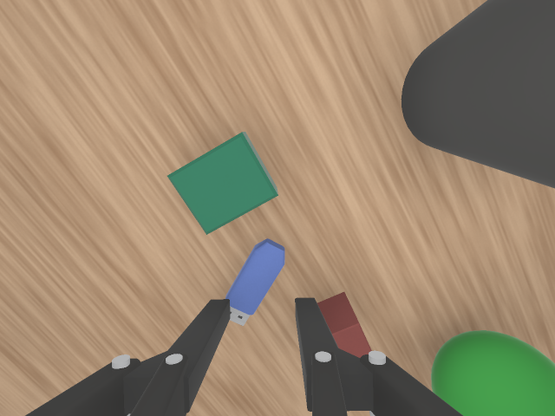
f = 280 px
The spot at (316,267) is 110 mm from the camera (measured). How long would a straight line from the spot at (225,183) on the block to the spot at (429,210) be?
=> 76 mm
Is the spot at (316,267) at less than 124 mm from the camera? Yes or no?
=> yes
